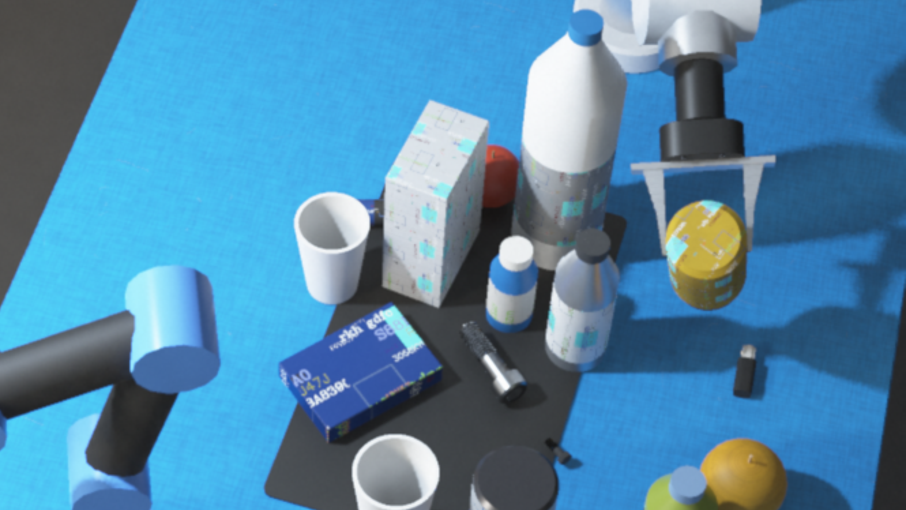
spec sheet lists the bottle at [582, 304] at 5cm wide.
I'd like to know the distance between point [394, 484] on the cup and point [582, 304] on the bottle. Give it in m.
0.21
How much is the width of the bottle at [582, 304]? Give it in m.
0.05
